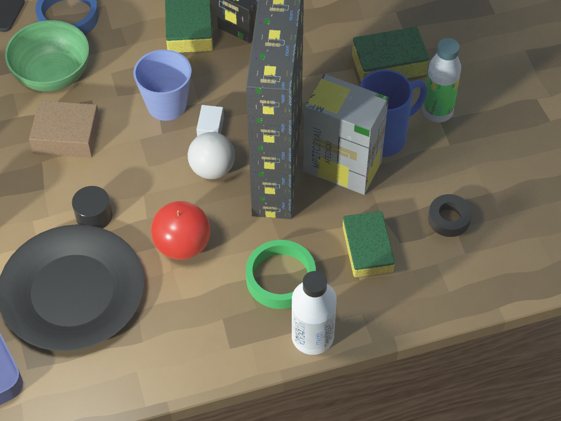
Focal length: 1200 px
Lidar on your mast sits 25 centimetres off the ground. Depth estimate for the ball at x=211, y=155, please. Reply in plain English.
167 centimetres.
